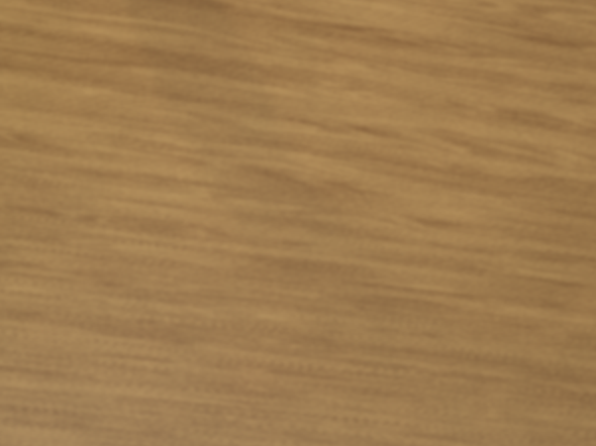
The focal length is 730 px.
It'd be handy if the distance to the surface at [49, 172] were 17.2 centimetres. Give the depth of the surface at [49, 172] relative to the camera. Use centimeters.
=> 141
